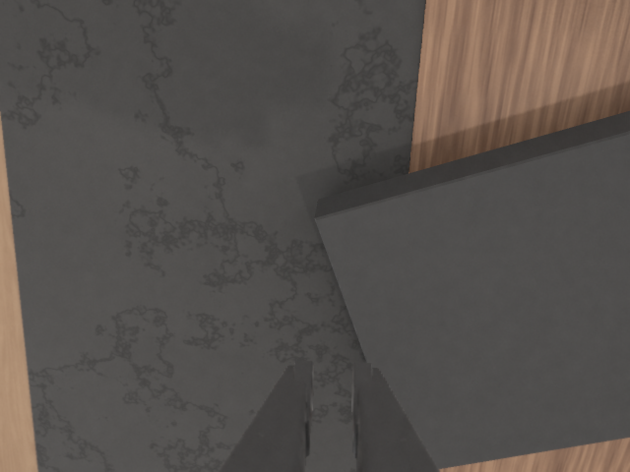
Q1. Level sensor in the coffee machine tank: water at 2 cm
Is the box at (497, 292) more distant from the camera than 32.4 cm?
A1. No

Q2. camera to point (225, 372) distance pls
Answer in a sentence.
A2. That's 27 cm.

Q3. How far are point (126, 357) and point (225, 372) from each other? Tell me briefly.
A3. Around 5 cm.

